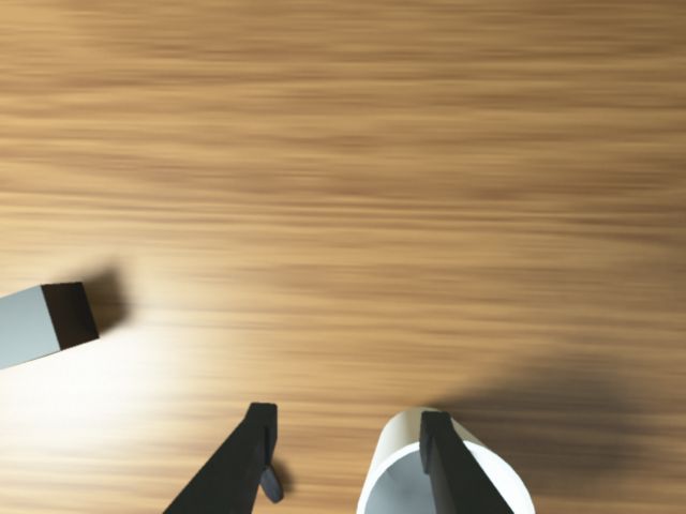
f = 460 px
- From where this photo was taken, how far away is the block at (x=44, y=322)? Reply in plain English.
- Estimated at 0.27 meters.
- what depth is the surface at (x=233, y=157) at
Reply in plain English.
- About 0.307 meters.
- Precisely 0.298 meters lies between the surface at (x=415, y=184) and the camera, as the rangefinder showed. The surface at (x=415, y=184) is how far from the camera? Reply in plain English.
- It's 0.298 meters, as stated.
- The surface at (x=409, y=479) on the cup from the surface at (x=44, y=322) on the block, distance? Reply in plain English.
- I get 0.239 meters.
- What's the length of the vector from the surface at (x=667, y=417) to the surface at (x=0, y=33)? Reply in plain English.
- Straight line: 0.5 meters.
